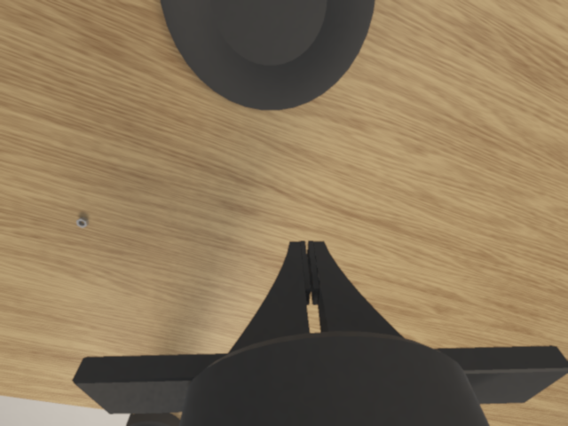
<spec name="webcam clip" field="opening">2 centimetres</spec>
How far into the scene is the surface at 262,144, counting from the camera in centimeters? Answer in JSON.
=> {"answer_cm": 28.8}
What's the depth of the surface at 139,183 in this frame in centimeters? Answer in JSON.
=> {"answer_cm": 29.8}
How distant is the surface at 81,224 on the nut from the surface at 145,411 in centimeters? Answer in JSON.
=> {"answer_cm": 29.8}
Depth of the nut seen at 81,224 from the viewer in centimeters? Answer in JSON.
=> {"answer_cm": 31.2}
